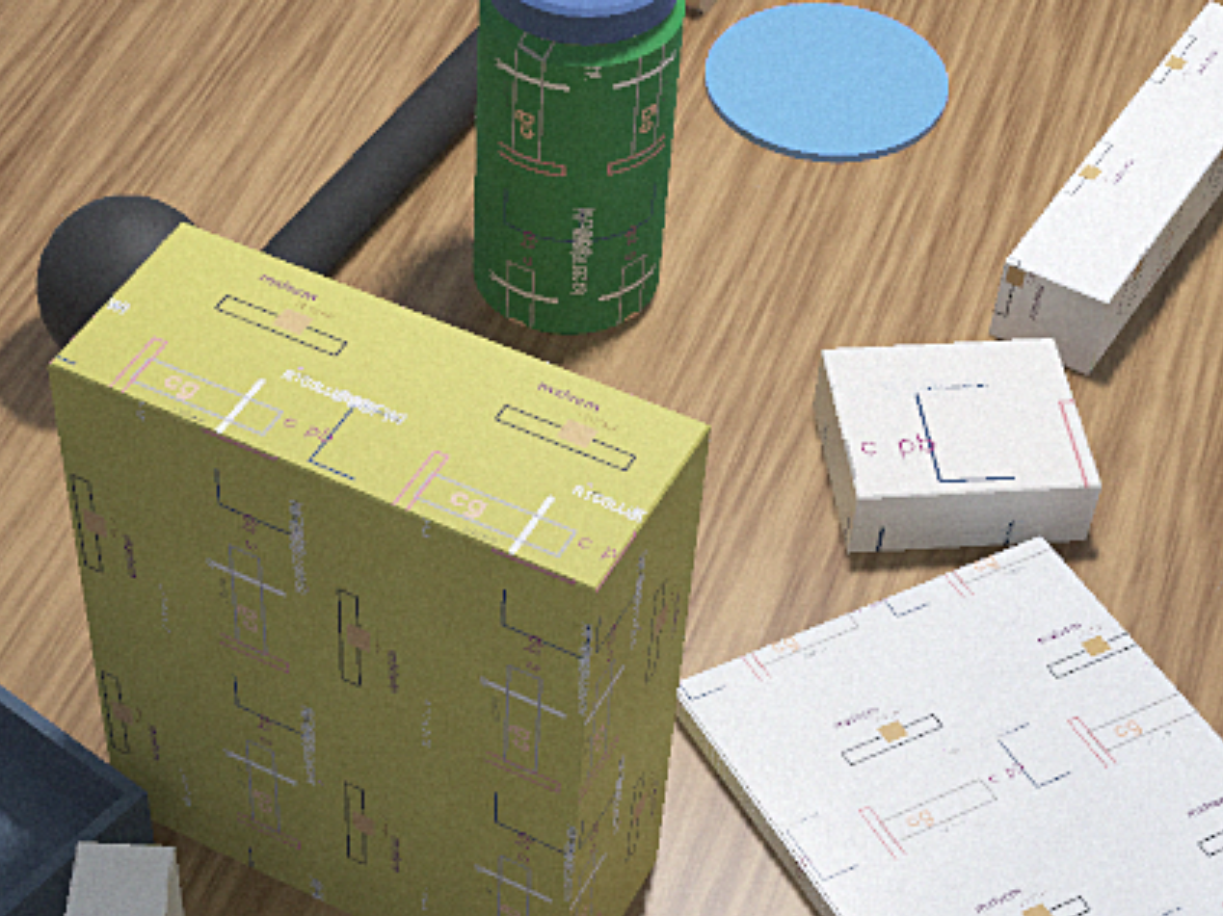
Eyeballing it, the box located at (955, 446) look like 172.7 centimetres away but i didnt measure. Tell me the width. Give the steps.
Depth ≈ 89.3 cm
Edge pixels: (824, 451), (1084, 438)
Size in the image = √((1084 - 824)² + (451 - 438)²) = 260 px
Focal length ≈ 2570 px
True size = depth × size in the image / focal length = 89.3 × 260 / 2570 = 9.0 cm
